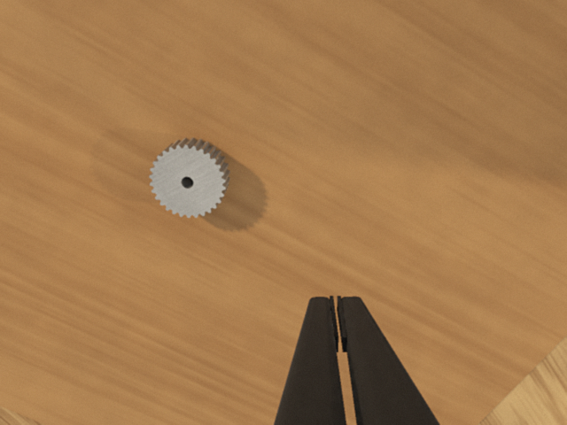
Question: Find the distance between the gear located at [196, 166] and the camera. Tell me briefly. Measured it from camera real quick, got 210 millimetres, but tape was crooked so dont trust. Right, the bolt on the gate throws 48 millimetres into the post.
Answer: Around 199 millimetres.

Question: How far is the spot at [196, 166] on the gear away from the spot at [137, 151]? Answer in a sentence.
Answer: That's roughly 33 millimetres.

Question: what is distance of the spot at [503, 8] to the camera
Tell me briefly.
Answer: Approximately 182 millimetres.

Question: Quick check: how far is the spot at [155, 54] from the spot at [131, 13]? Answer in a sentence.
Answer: I get 18 millimetres.

